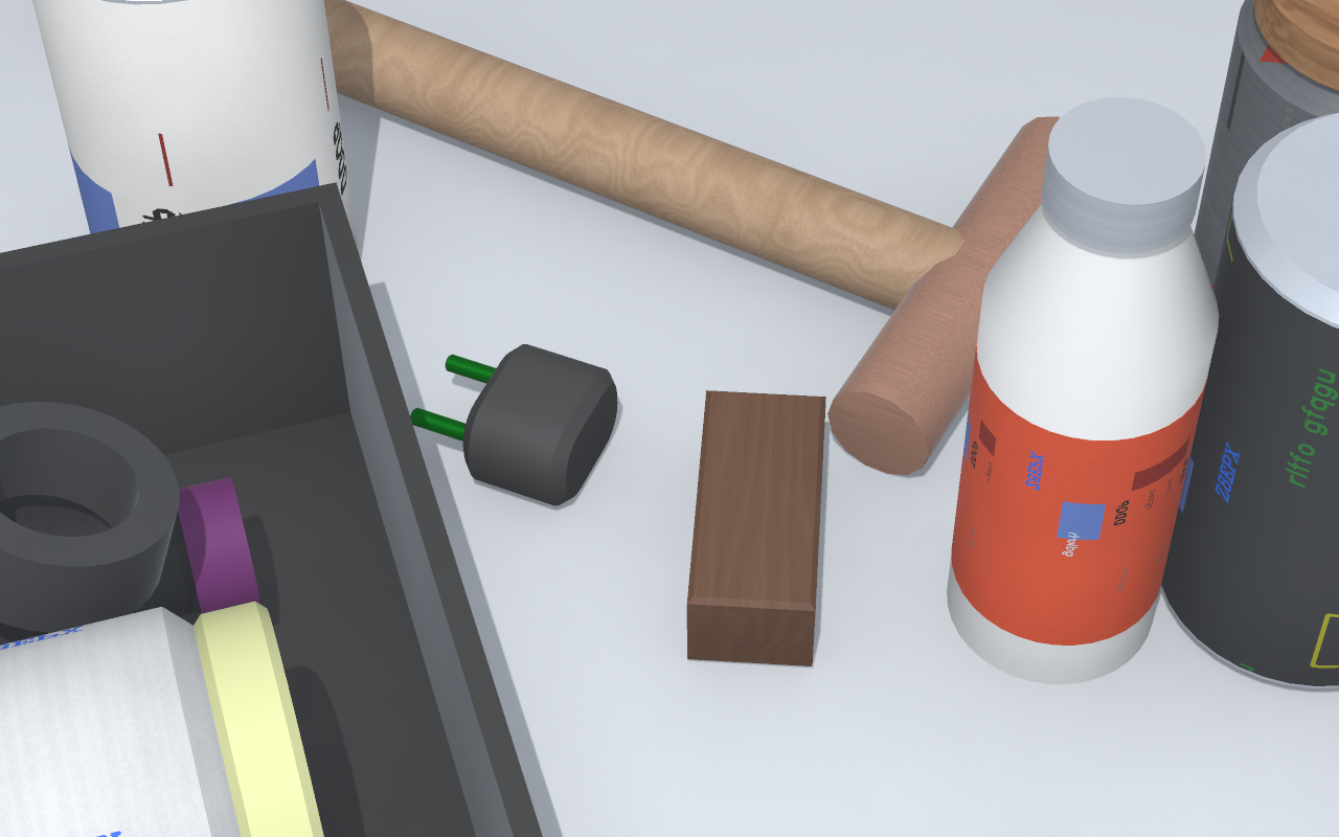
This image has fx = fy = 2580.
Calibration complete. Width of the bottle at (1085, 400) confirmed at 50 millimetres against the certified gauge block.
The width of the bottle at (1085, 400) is 50 millimetres.
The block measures 30 millimetres across.
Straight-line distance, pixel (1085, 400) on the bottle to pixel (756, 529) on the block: 108 millimetres.
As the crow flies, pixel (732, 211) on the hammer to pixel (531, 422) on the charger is 97 millimetres.
